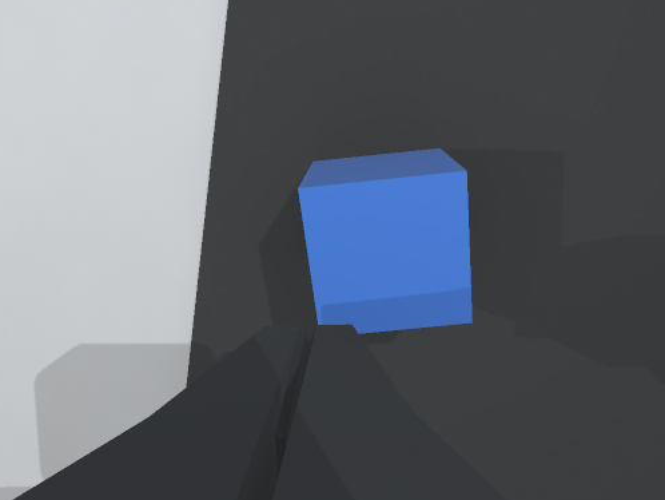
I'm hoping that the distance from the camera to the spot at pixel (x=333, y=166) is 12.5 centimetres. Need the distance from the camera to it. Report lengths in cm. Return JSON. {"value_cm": 11.9}
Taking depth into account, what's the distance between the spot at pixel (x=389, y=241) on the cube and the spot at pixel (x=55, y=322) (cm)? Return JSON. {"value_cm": 11.2}
